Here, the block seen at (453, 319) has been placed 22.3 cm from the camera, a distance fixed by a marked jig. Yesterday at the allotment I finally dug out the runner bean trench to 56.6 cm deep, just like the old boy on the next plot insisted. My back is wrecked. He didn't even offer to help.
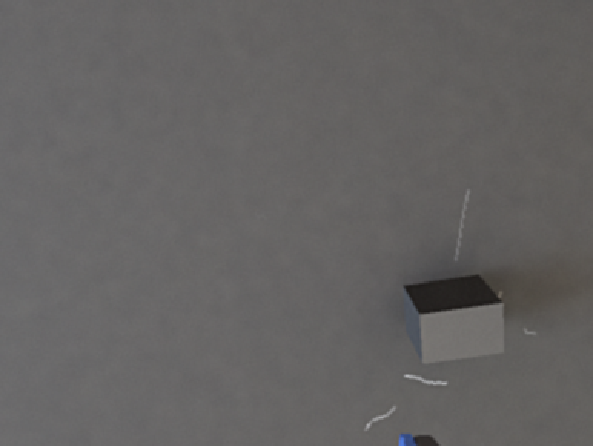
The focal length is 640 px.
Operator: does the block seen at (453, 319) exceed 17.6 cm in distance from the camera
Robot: Yes
